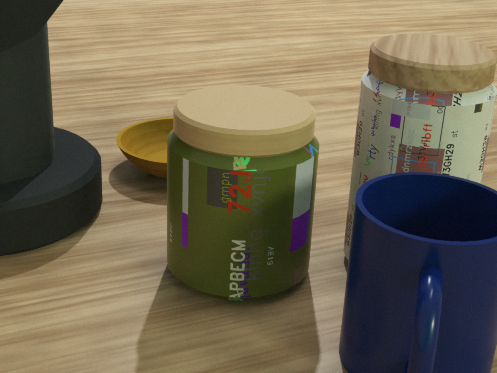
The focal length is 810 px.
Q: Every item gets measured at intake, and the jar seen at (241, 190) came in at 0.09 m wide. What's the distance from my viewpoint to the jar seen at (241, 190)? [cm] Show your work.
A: True size: about 9.0 cm (from the question)
Edge pixels: (167, 186), (314, 199)
Size in pixels = sqrt((314 - 167)^2 + (199 - 186)^2) = 148 px
Depth = focal length * true size / size in pixels = 810 * 9.0 / 148 = 49.3 cm
